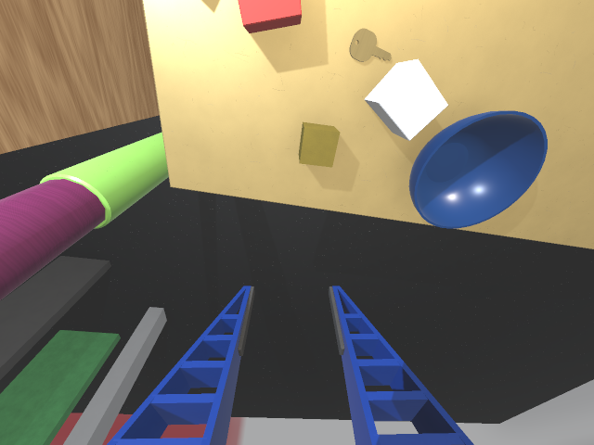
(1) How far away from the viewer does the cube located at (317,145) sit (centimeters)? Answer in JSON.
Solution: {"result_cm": 25}
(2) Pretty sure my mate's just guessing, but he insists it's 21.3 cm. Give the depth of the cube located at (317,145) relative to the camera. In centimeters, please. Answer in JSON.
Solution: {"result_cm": 25}
